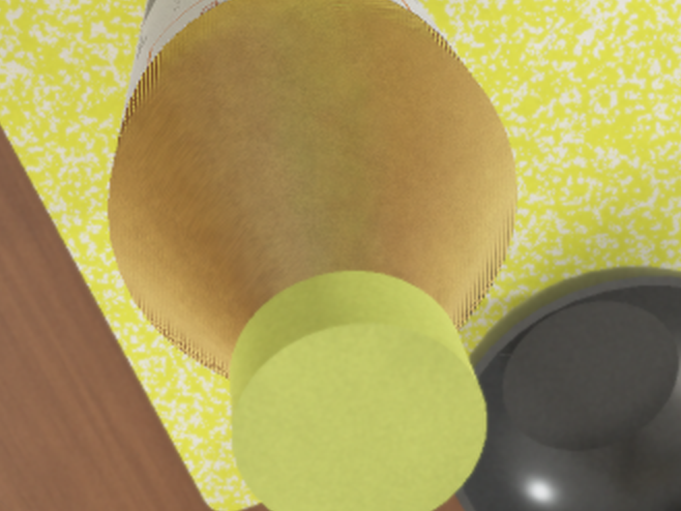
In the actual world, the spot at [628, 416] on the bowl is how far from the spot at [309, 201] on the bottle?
That's roughly 26.6 cm.
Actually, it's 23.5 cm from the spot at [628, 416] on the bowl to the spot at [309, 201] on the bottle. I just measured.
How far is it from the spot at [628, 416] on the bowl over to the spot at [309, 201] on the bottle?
23.5 cm, as you mentioned.
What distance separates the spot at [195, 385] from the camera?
That's 32.3 cm.
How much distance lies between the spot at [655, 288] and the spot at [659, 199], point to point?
2.5 cm
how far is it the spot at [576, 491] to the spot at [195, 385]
12.2 cm
